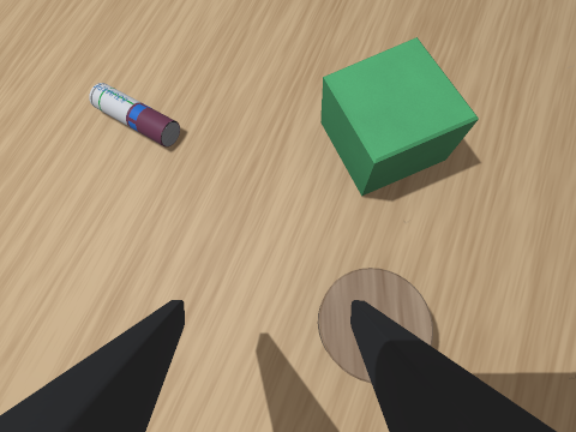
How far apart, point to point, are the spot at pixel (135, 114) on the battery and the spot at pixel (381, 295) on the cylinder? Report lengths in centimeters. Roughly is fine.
Approx. 18 centimeters.

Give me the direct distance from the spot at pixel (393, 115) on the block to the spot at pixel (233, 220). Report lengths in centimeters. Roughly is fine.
Approx. 11 centimeters.

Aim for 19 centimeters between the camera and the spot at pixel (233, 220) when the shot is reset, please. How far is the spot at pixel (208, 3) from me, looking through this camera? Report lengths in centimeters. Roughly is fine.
Approx. 26 centimeters.

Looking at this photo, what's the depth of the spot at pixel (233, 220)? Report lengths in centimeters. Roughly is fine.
Approx. 21 centimeters.

